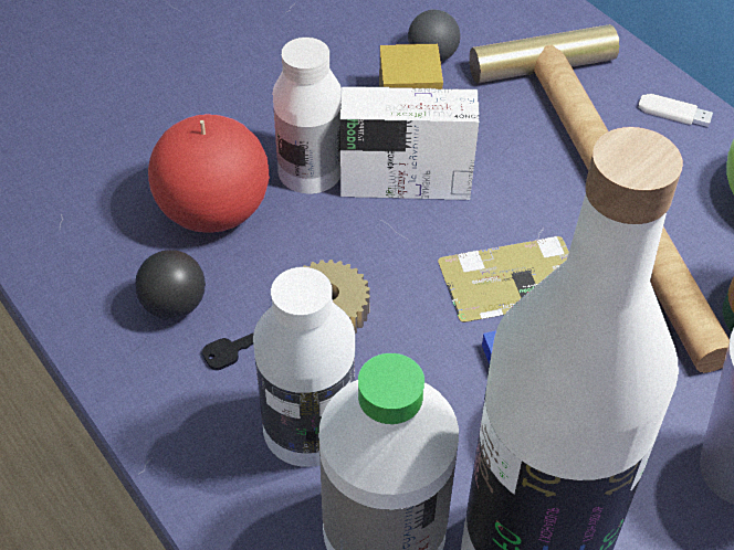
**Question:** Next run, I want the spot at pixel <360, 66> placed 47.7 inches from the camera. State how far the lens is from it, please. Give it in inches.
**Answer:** 34.3 inches

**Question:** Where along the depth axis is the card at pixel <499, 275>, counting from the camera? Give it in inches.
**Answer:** 29.2 inches

